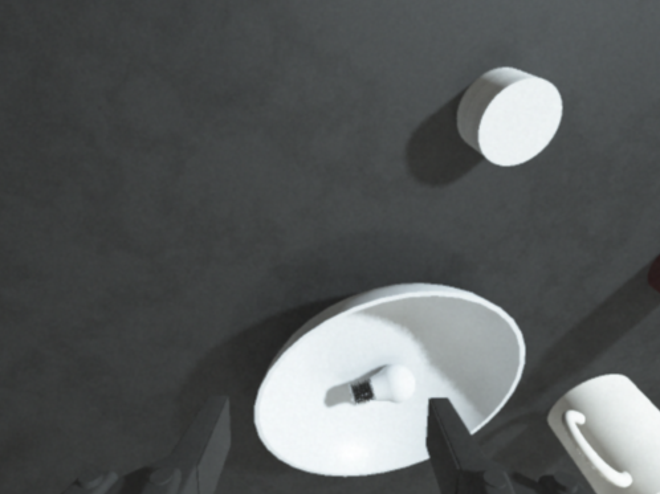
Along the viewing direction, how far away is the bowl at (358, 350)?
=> 31.3 cm
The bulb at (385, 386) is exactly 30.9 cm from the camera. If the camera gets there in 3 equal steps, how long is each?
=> 10.3 cm
